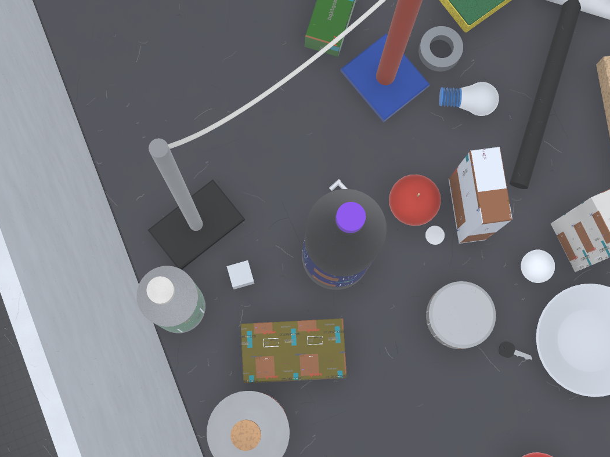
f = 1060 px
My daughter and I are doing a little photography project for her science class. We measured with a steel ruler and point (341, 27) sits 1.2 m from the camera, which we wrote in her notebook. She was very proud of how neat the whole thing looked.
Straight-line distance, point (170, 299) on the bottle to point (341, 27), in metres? 0.392 m
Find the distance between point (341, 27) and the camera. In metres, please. 1.2 m
